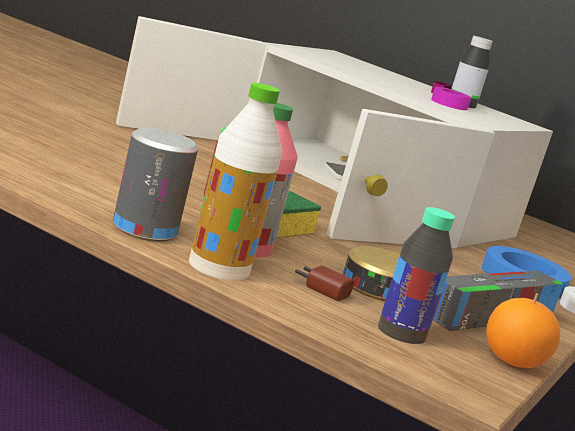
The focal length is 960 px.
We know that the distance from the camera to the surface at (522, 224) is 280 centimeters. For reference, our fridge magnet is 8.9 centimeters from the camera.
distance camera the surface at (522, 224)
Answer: 280 centimeters, going by the figure you gave.
